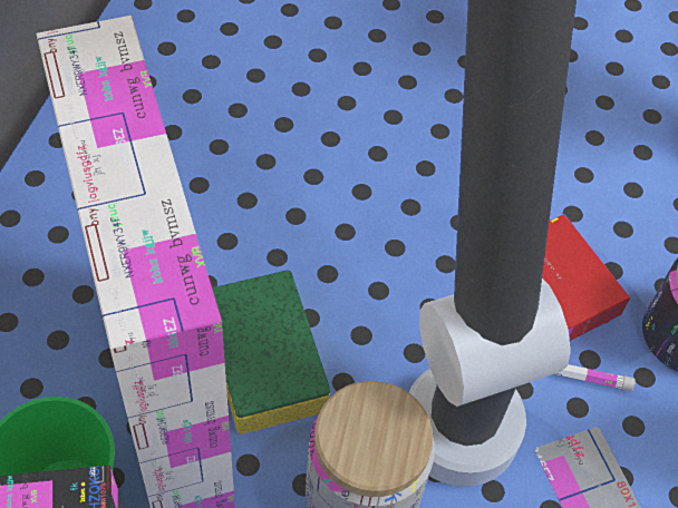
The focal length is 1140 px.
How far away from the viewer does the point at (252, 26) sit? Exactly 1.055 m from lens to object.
1.055 m.

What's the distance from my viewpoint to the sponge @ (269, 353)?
0.835 m.

